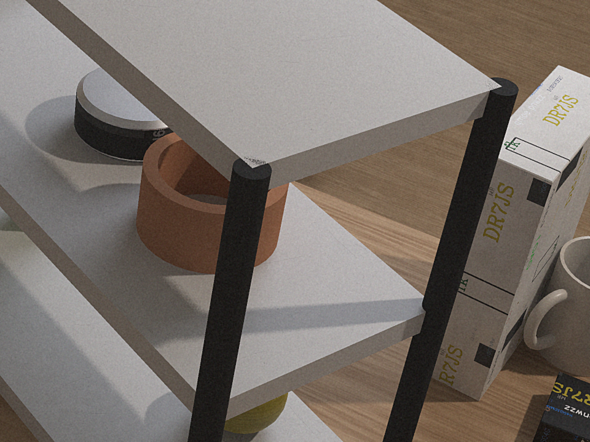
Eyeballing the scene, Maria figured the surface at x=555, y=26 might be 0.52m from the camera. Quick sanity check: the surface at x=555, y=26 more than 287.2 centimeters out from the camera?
yes
